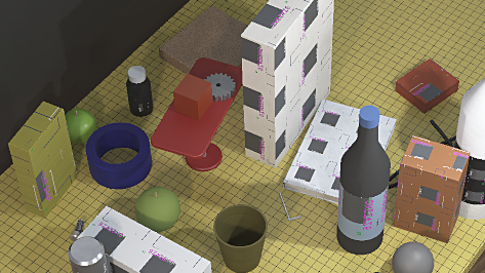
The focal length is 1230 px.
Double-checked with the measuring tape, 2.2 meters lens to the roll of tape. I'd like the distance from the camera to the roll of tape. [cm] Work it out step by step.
Distance: about 220.0 cm (from the question)
So the depth is 220.0 cm.
